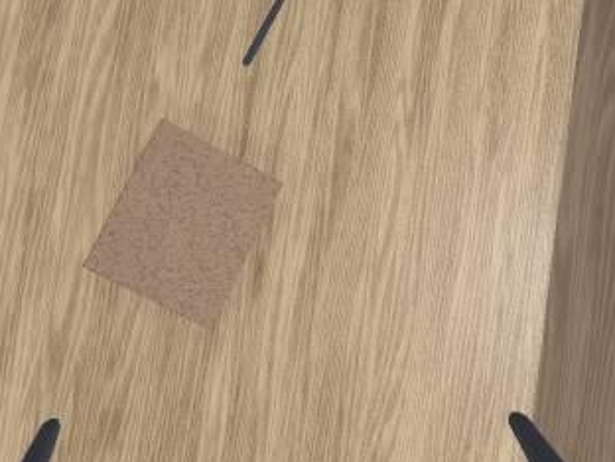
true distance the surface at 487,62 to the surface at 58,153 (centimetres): 34.5
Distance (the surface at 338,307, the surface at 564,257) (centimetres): 127
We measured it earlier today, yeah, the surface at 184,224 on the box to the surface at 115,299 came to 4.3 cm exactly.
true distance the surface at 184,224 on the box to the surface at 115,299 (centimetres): 4.3
